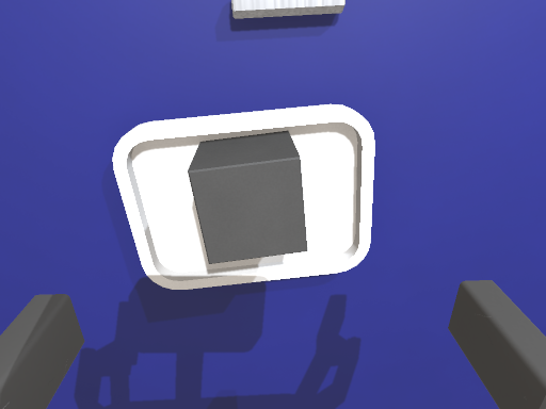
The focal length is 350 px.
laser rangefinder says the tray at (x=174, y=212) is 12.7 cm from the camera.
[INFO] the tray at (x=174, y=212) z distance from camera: 12.7 cm
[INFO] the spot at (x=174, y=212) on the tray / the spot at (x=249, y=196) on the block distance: 4.4 cm
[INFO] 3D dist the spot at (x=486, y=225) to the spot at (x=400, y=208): 3.8 cm
